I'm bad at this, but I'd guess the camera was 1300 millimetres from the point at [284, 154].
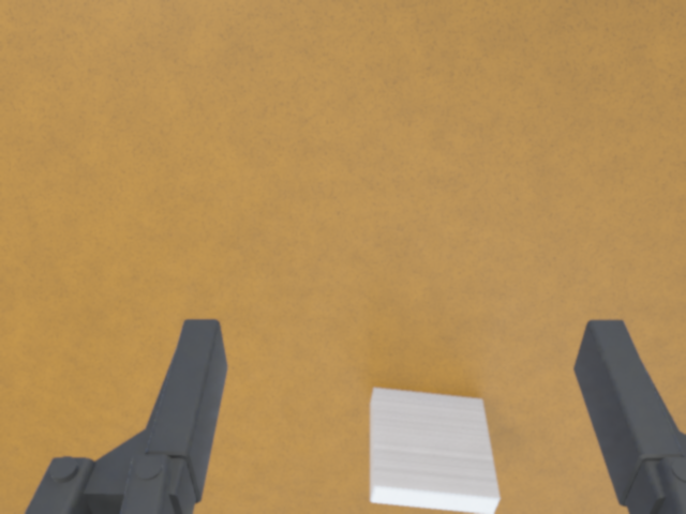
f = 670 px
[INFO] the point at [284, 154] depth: 1286 millimetres
